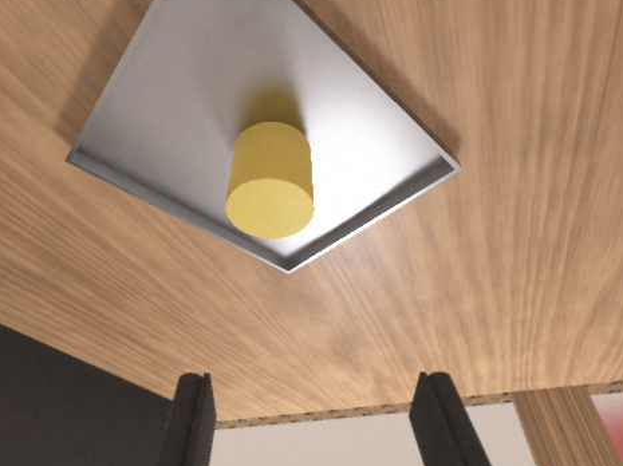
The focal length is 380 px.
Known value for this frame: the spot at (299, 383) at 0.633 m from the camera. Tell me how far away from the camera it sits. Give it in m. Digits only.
0.633
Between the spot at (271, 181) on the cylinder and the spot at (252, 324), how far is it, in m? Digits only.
0.299
